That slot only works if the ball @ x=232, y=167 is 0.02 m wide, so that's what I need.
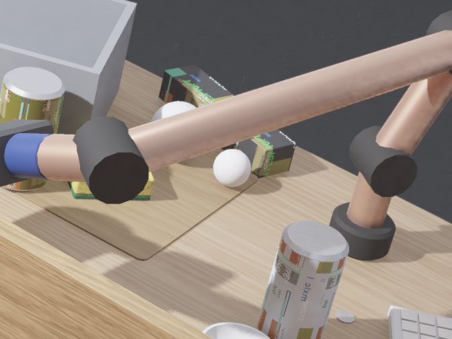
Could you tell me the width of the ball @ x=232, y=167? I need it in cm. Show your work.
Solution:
Distance from the camera ≈ 181.4 cm
Edges: (213, 168), (250, 168)
Apparent size = 250 - 213 = 37 px
Focal length ≈ 1610 px
Real size = distance from the camera * apparent size / focal length = 181.4 * 37 / 1610 = 4.2 cm
